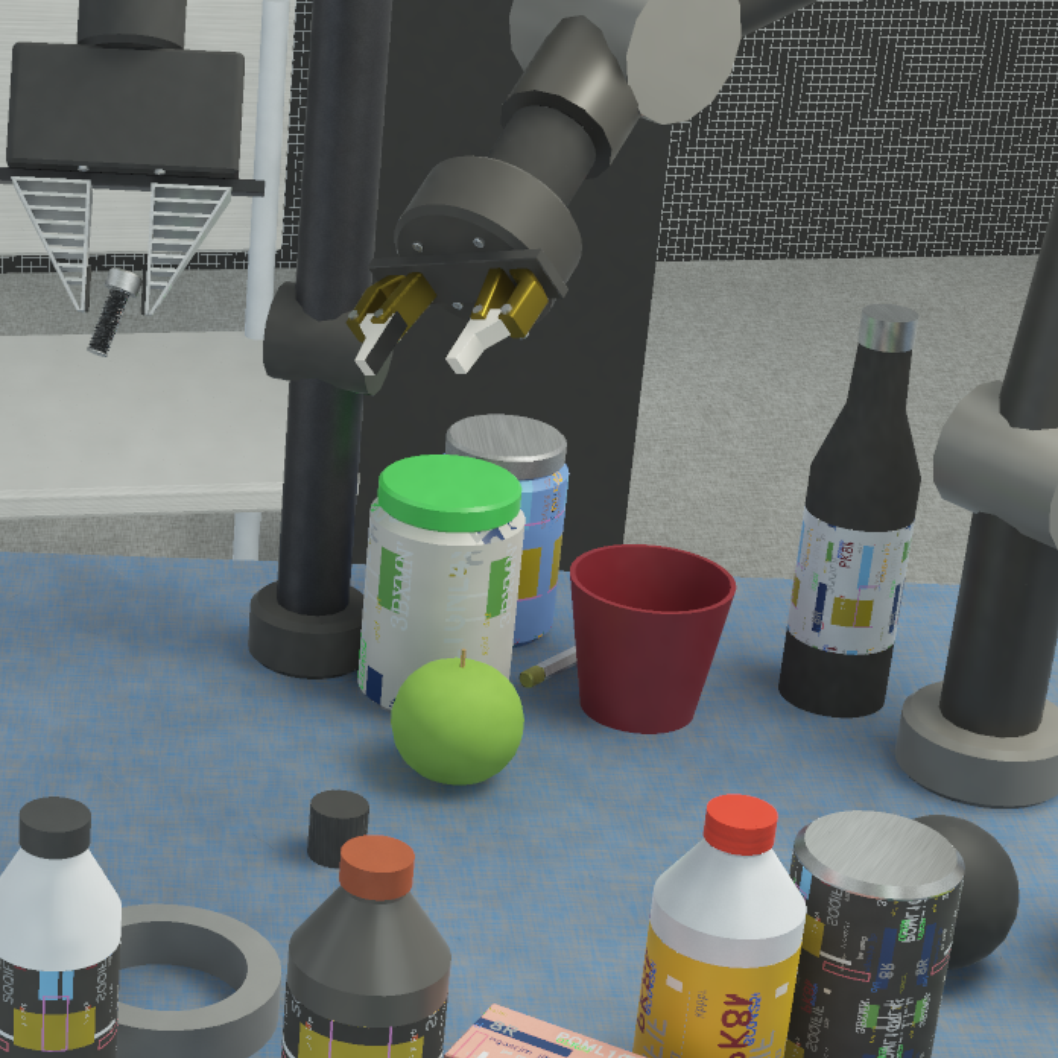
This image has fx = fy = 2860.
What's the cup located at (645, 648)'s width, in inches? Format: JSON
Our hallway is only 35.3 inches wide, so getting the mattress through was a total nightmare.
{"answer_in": 3}
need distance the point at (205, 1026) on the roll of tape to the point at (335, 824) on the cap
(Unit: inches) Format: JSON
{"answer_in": 7.6}
